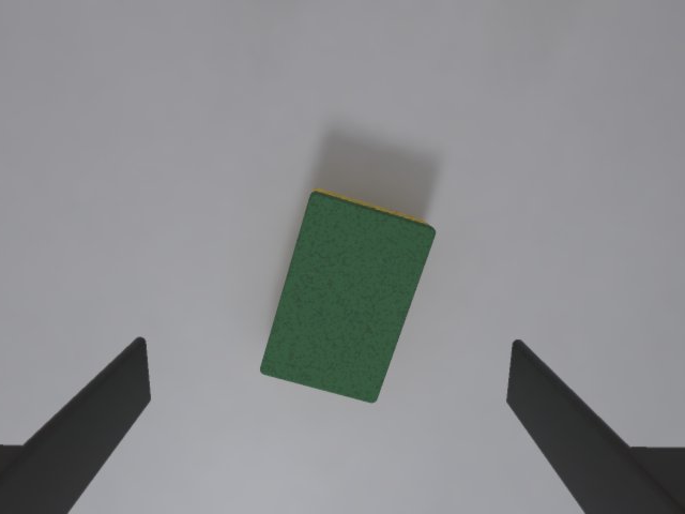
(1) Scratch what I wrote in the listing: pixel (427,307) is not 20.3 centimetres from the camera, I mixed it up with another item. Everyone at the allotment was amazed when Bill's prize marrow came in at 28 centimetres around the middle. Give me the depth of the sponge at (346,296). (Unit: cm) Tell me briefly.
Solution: About 19.7 centimetres.
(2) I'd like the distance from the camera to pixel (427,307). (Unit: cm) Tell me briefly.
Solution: About 22.7 centimetres.
